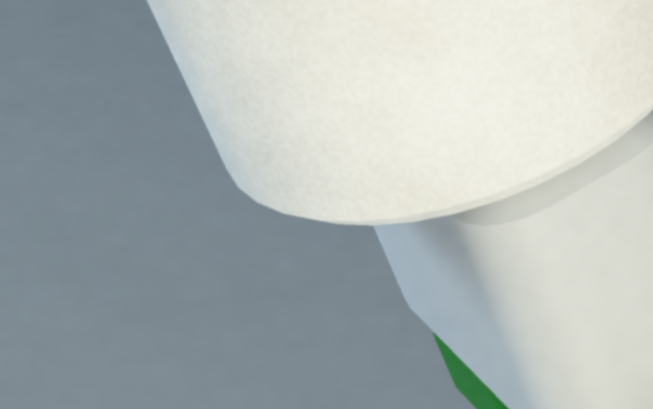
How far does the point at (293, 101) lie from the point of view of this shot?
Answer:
26.3 centimeters.
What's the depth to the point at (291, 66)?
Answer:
25.9 centimeters.
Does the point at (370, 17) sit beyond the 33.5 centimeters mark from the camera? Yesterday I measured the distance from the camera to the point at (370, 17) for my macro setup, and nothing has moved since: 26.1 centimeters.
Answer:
No.
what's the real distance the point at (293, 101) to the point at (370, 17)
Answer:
1.8 centimeters.
